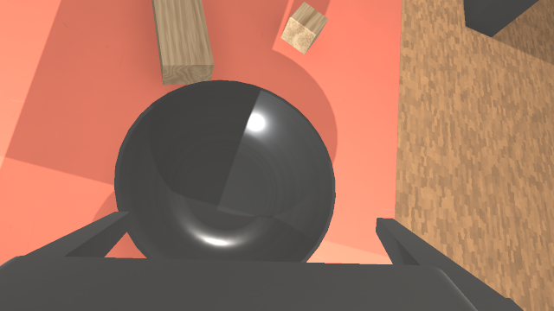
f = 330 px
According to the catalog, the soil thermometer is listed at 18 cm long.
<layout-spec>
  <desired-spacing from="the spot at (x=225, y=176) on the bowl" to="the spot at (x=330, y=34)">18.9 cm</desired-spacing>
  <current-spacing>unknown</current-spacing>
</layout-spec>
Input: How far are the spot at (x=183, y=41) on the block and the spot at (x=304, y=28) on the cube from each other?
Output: Just about 13.3 cm.
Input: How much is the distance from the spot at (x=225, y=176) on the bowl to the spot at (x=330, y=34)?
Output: Approximately 23.7 cm.
